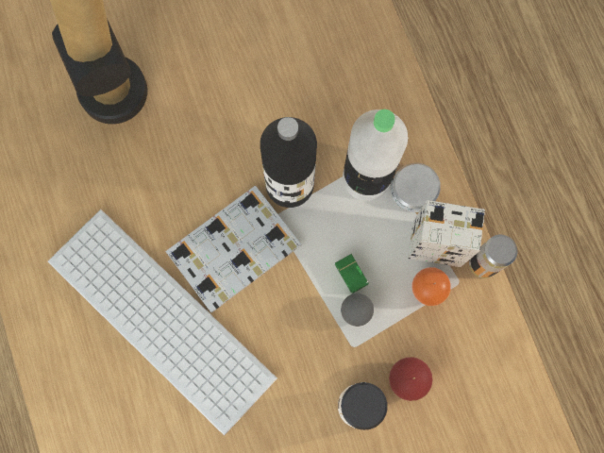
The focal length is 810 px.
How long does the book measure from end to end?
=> Roughly 20 cm at its longest.
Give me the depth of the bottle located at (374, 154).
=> The depth is 123 cm.
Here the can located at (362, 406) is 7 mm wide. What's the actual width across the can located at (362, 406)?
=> 7 mm can't be right. It looks like about 7 cm.
